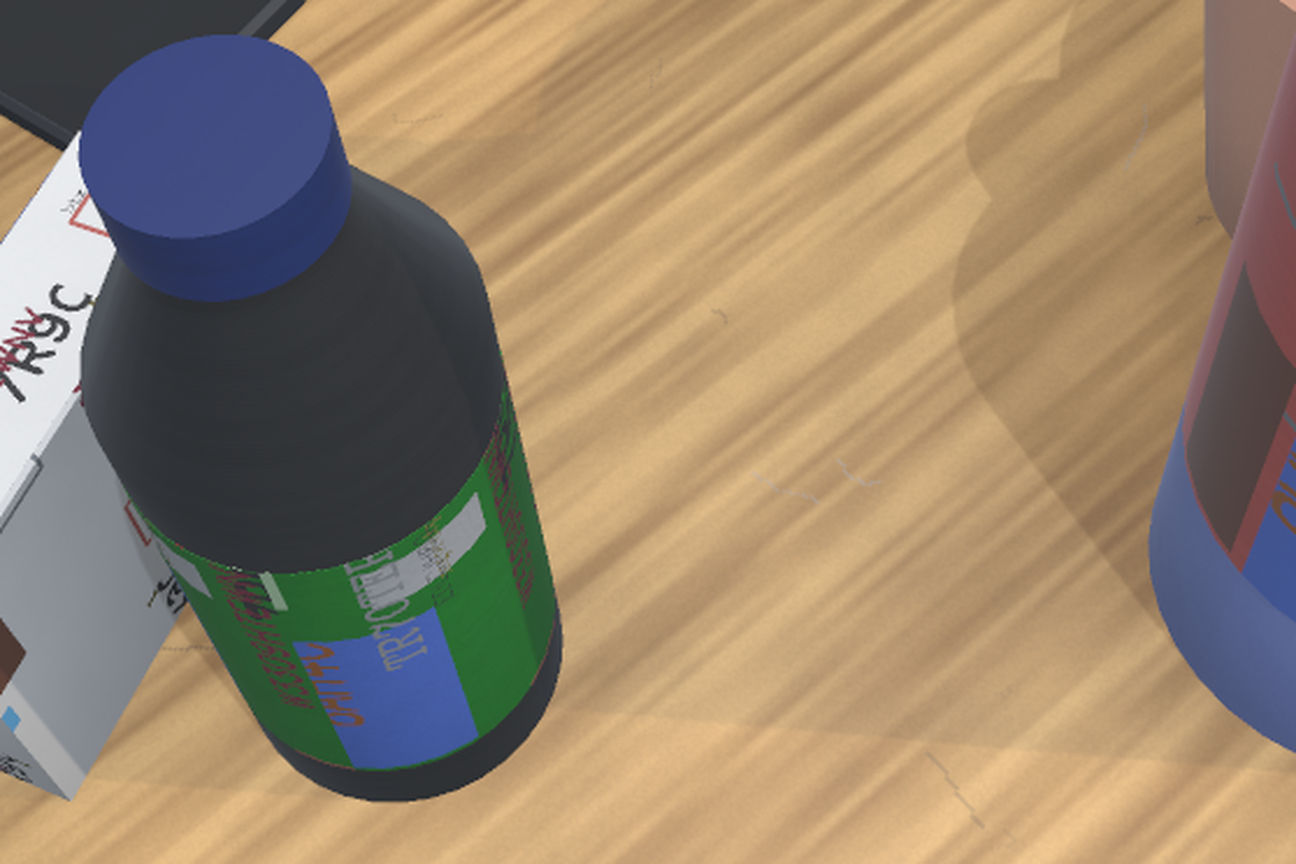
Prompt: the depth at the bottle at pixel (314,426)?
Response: 255 mm

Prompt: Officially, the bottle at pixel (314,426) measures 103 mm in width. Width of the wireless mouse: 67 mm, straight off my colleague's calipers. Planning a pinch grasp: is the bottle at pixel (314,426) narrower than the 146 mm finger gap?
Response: Yes

